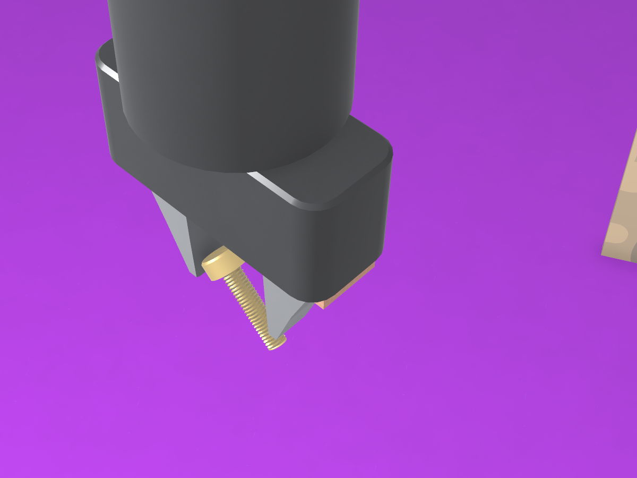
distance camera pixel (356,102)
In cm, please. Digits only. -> 212
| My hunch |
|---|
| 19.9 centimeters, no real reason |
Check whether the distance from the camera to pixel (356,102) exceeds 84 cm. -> Yes
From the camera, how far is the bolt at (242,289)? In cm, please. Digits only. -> 39.6
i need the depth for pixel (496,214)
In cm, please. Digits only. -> 193.2
